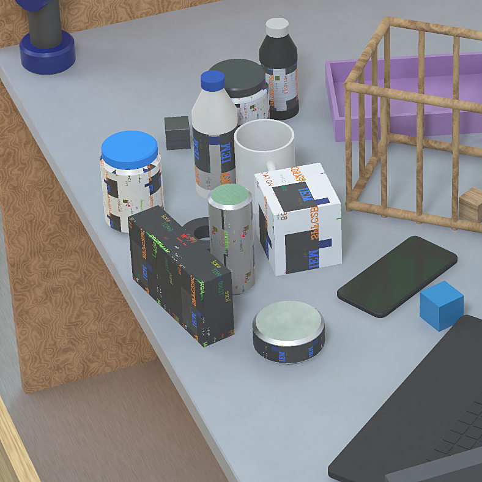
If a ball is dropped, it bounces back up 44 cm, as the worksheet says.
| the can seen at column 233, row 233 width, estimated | 5 cm |
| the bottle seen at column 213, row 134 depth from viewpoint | 303 cm |
